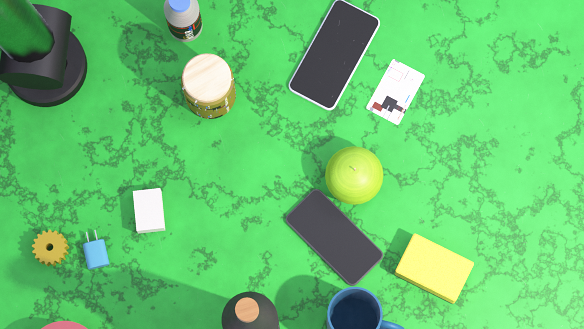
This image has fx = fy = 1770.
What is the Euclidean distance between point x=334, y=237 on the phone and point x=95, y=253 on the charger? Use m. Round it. roughly 0.3 m
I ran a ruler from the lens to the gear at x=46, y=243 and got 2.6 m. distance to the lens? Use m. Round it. It's 2.6 m away.
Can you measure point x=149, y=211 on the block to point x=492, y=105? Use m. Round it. Straight line: 0.5 m.
